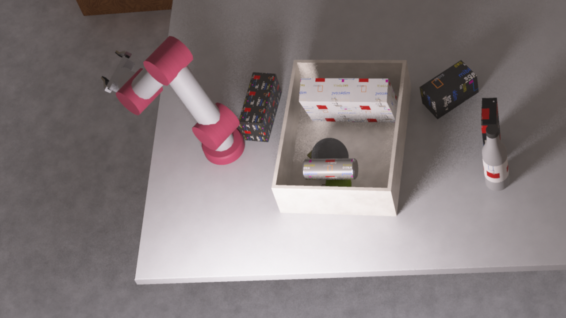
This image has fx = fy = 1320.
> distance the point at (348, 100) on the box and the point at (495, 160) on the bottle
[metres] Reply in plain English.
The distance is about 0.41 metres.
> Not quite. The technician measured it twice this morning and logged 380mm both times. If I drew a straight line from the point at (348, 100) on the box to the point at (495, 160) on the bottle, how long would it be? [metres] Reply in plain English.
From what you told me, 0.38 metres.
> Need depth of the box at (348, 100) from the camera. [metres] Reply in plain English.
The depth is 3.13 metres.
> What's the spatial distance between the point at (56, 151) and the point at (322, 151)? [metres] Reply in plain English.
1.58 metres
